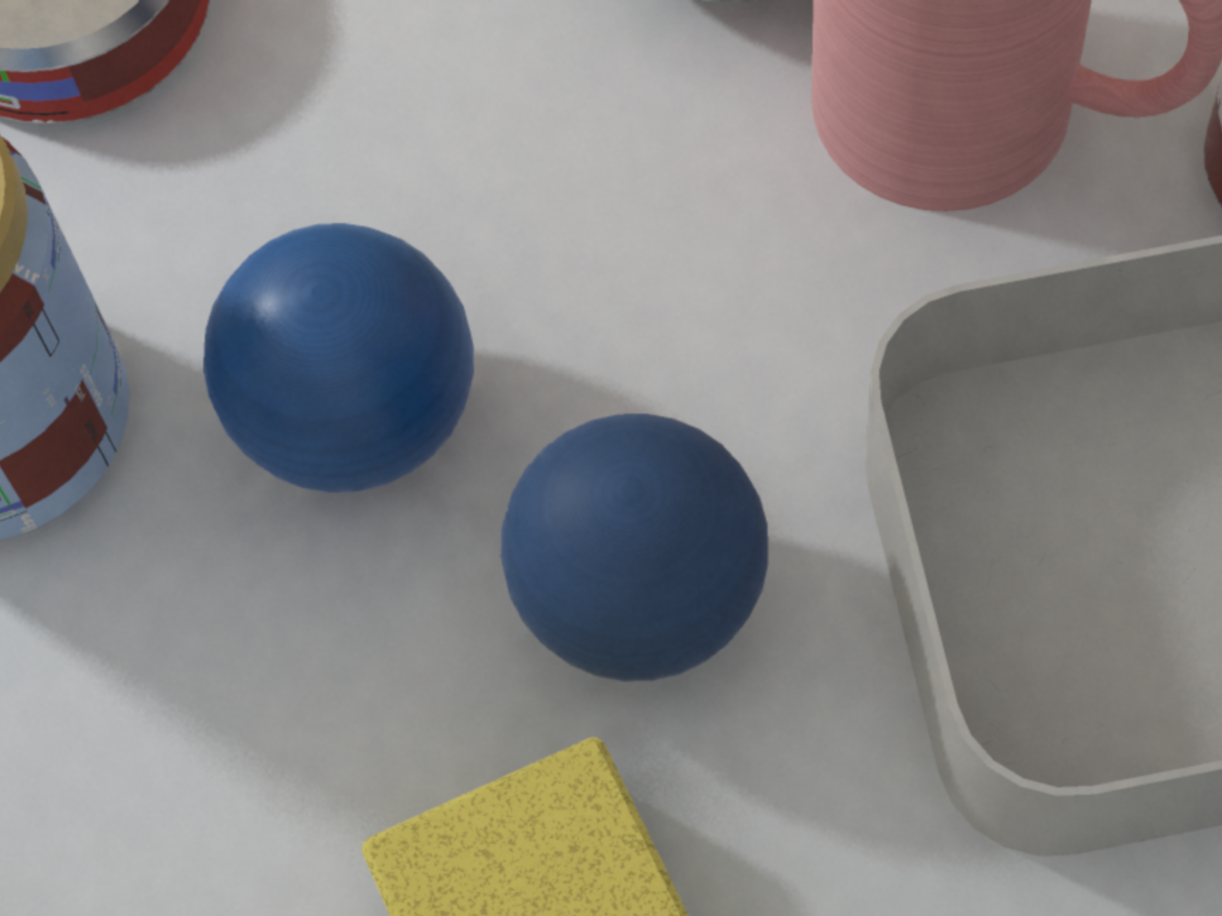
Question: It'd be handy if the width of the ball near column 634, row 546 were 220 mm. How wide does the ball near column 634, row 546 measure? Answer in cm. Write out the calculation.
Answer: Depth ≈ 64.9 cm
Endpoints: (501, 547), (766, 547)
Size in pixels = 766 - 501 = 265 px
Focal length ≈ 2670 px
Real size = depth × size in pixels / focal length = 64.9 × 265 / 2670 = 6.4 cm
